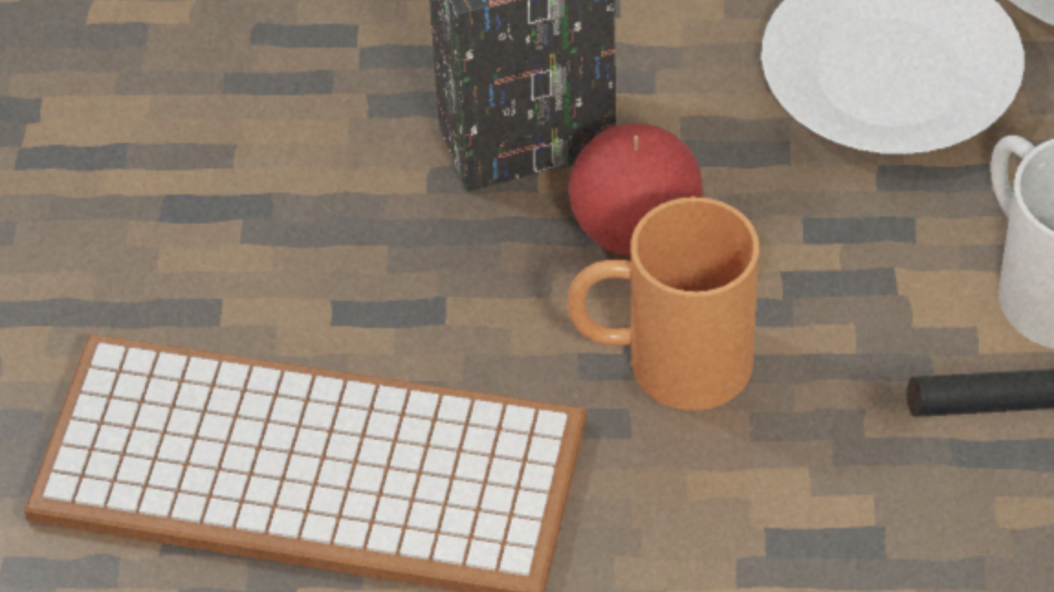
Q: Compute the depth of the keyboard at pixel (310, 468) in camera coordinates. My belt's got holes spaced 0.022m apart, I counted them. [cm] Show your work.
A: Physical size ≈ 30.0 cm
Edge pixels: (57, 424), (563, 506)
Size in pixels = sqrt((563 - 57)^2 + (506 - 424)^2) = 513 px
Focal length ≈ 3080 px
Distance = focal length * physical size / size in pixels = 3080 * 30.0 / 513 = 180.1 cm
